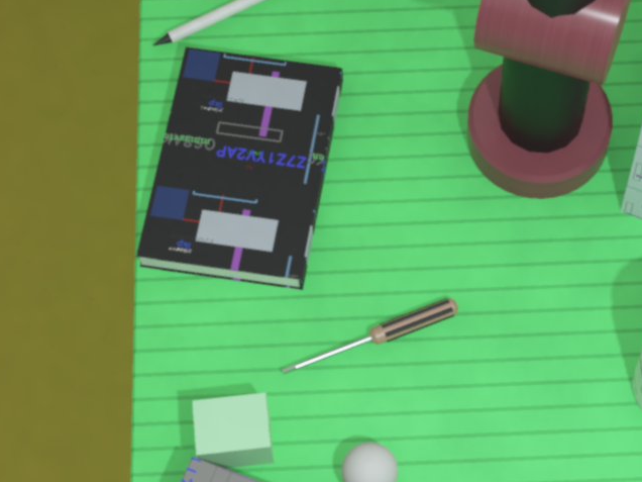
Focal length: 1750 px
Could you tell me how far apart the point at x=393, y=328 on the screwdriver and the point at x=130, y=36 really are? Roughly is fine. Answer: 106 centimetres.
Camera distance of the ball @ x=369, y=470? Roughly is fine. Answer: 121 centimetres.
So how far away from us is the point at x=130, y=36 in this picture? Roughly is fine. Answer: 224 centimetres.
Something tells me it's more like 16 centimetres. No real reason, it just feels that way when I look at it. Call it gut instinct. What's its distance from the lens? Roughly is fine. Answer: 224 centimetres.
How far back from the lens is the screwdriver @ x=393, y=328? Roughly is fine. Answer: 128 centimetres.
